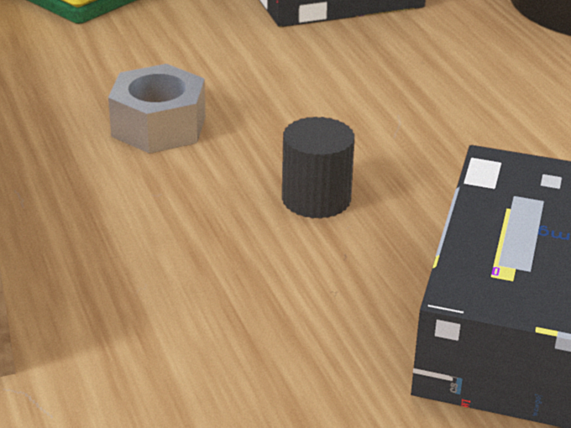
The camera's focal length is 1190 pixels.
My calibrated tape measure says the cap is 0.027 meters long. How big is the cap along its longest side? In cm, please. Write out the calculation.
Physical span ≈ 2.7 cm (from the question)
So the length is 2.7 cm.
